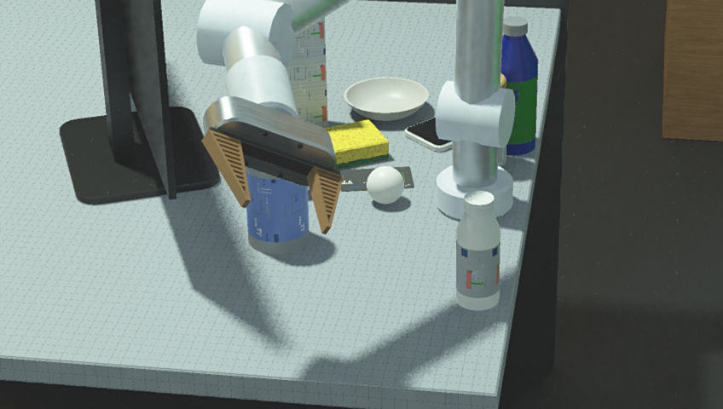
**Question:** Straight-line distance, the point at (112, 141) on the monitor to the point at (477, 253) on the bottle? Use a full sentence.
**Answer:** The direct distance between the point at (112, 141) on the monitor and the point at (477, 253) on the bottle works out to 1.8 feet.

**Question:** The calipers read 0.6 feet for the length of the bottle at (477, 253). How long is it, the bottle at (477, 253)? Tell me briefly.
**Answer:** Along its longest axis, the bottle at (477, 253) measures 0.6 feet.

